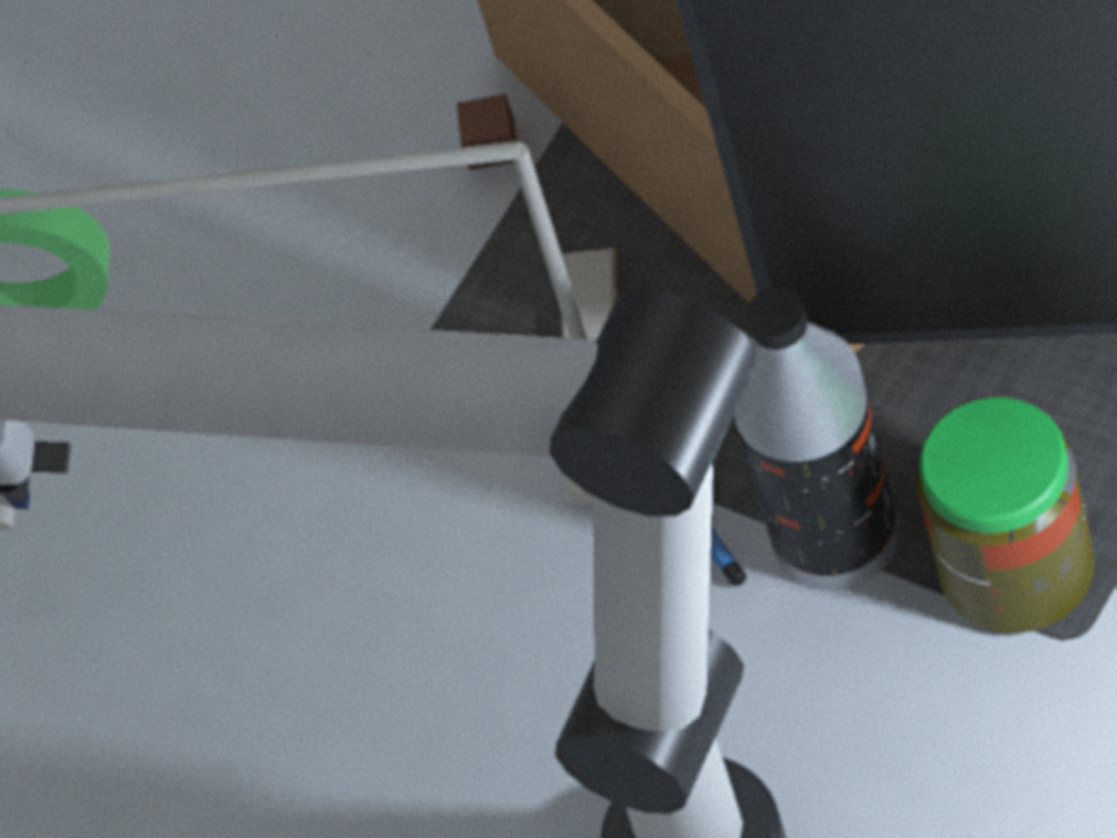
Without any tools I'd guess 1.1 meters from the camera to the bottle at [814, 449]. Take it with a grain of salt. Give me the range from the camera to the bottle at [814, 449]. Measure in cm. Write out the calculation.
True size ~ 7.0 cm
Edges: (744, 455), (873, 420)
Size in pixels = sqrt((873 - 744)**2 + (455 - 420)**2) = 134 px
Focal length ~ 6770 px
Distance from the camera = focal length * true size / size in pixels = 6770 * 7.0 / 134 = 353.7 cm
